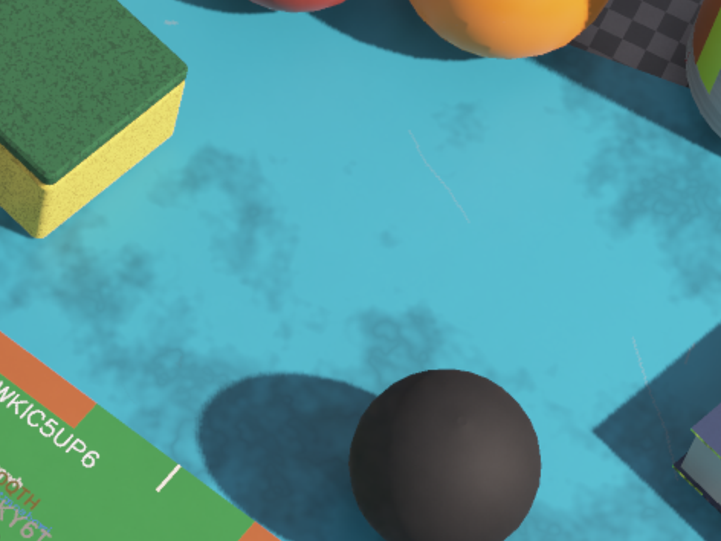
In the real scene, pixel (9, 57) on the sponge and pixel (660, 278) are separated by 0.7 feet, point to point.
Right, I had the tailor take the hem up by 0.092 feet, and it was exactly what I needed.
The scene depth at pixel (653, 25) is 4.6 feet.
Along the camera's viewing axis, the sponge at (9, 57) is 4.3 feet out.
